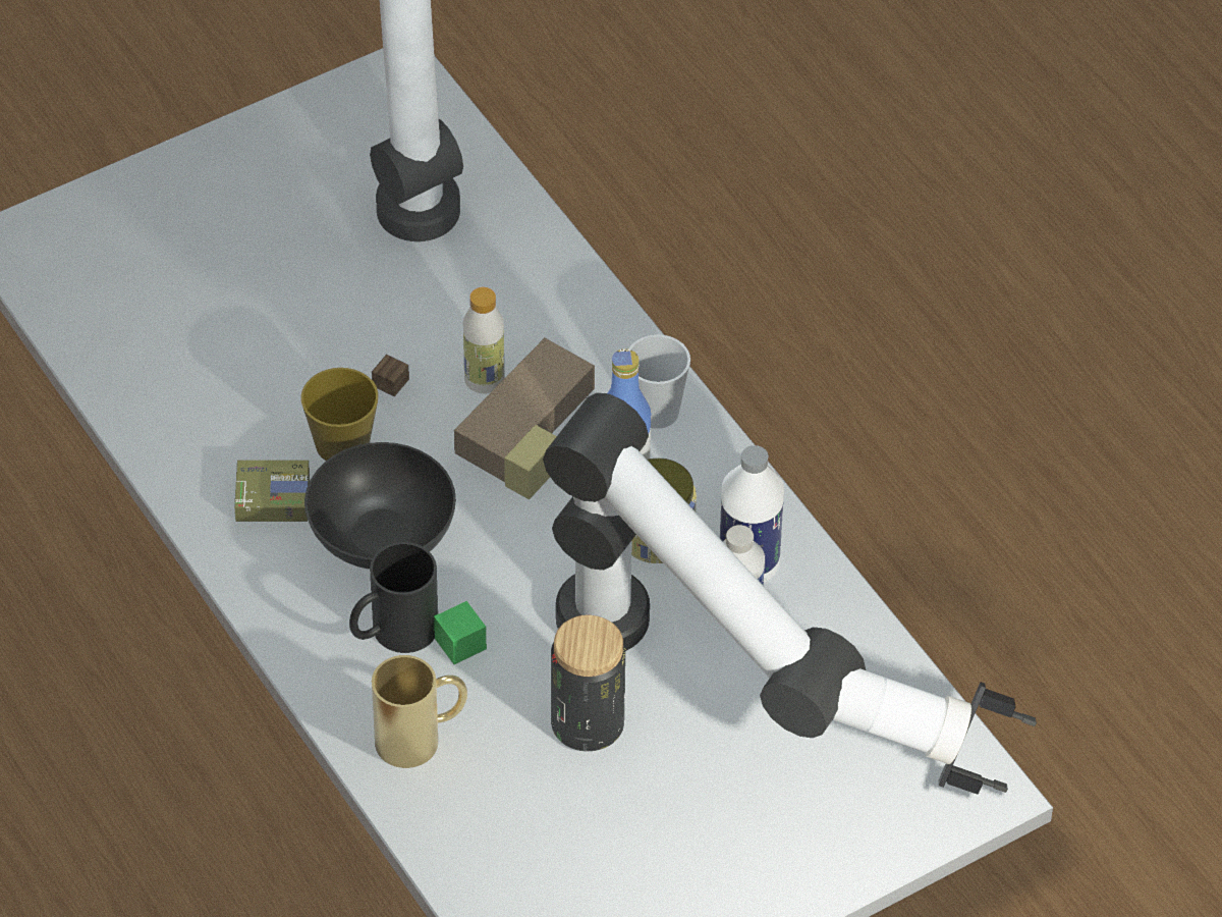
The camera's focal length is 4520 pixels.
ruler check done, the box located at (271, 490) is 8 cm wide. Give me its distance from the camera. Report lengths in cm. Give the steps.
Real size = 8.0 cm, as given
Edge pixels: (235, 490), (304, 490)
Size in the image = 304 - 235 = 69 px
Distance from the camera = focal length * real size / size in the image = 4520 * 8.0 / 69 = 524.1 cm
